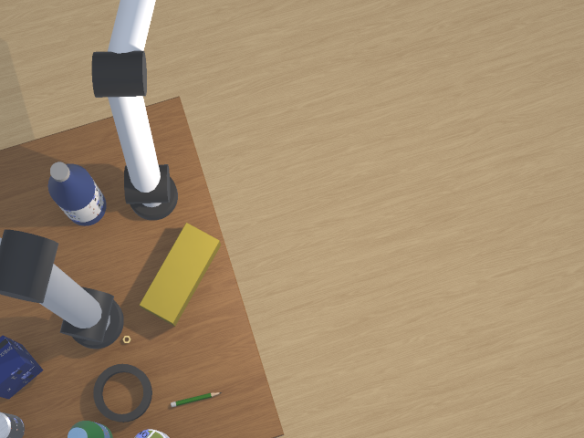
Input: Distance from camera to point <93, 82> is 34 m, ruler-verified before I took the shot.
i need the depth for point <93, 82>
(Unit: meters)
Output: About 2.06 m, going by the photo. Is 34 m a typo?
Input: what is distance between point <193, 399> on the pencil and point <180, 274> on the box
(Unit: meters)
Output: About 0.23 m
